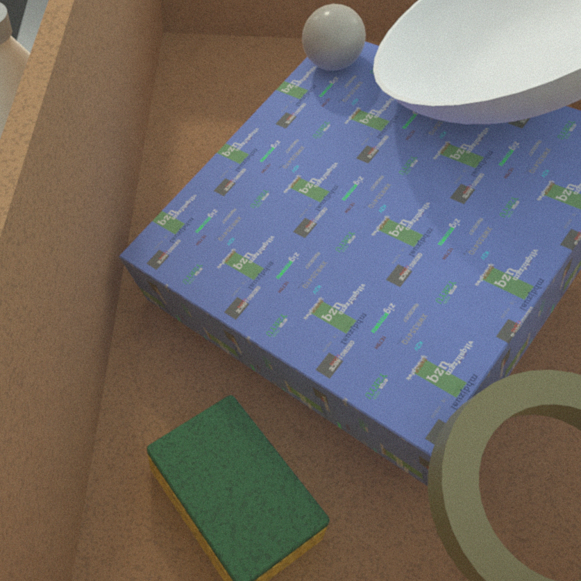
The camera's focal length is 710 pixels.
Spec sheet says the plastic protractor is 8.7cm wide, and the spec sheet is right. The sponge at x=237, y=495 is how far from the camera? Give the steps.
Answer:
Real span ≈ 6.4 cm
Opposite edges: (188, 527), (285, 462)
Span in pixels = √((285 − 188)² + (527 − 462)²) = 117 px
Distance = focal length × real span ÷ span in pixels = 710 × 6.4 ÷ 117 = 38.8 cm
